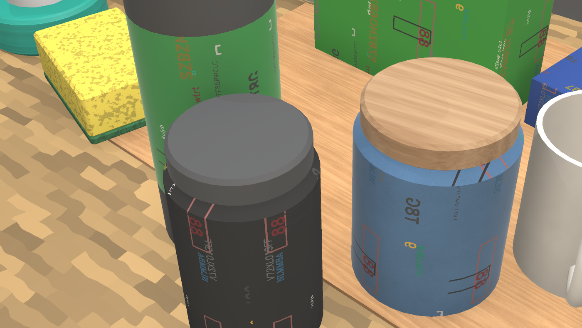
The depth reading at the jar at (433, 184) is 37 cm.
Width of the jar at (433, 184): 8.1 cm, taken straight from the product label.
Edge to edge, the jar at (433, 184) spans 8.1 cm.
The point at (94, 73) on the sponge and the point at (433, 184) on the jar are 28.8 cm apart.
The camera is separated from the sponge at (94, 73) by 56.3 cm.
